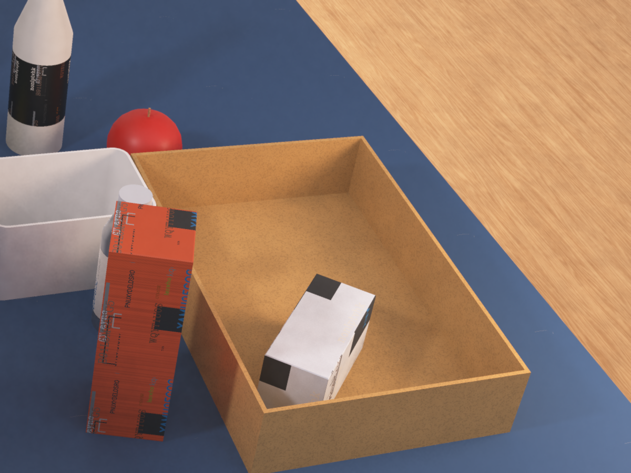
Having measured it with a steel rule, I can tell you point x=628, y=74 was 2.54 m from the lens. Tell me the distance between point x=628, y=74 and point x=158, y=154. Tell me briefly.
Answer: A straight line from point x=628, y=74 to point x=158, y=154 would be 1.52 m long.
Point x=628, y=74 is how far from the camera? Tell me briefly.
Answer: The range from the camera to point x=628, y=74 is 2.54 m.
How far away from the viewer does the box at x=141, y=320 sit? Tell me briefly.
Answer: The box at x=141, y=320 is at a depth of 0.95 m.
